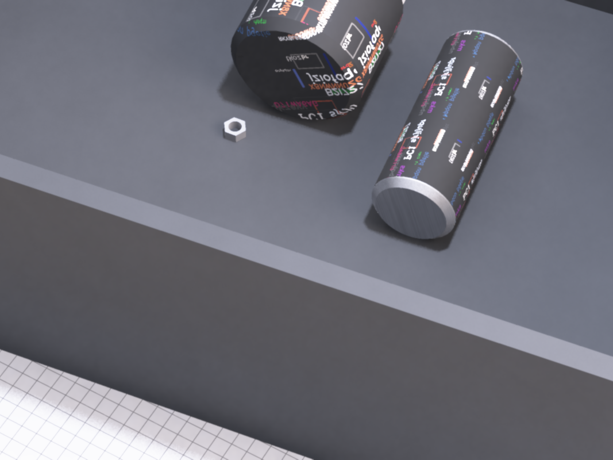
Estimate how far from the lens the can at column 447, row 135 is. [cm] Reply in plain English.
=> The range from the camera to the can at column 447, row 135 is 129 centimeters.
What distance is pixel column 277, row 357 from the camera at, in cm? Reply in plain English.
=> The z-distance from the camera to pixel column 277, row 357 is 115 centimeters.
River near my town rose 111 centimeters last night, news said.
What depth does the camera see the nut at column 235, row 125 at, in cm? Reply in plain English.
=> The z-distance from the camera to the nut at column 235, row 125 is 136 centimeters.
